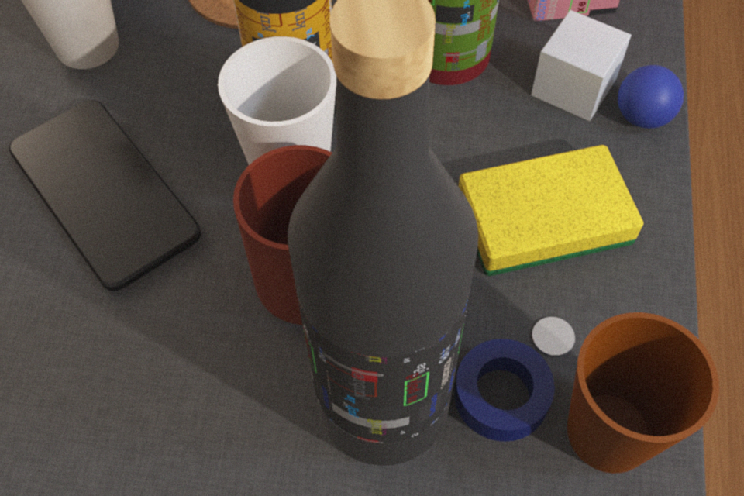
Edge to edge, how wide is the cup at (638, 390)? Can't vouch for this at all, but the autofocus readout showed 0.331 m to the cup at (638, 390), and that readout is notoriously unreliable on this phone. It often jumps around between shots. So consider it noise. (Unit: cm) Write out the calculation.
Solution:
Distance ≈ 44.9 cm
Opposite edges: (567, 425), (703, 344)
Span in pixels = √((703 − 567)² + (425 − 344)²) = 158 px
Focal length ≈ 860 px
Actual span = distance × span in pixels ÷ focal length = 44.9 × 158 ÷ 860 = 8.2 cm
